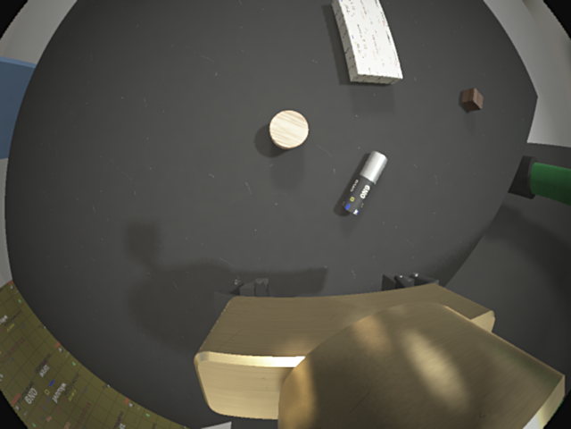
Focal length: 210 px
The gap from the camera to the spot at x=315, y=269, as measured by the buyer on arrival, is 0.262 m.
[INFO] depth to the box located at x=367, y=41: 0.165 m
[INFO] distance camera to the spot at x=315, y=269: 0.262 m
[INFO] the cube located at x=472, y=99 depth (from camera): 0.184 m
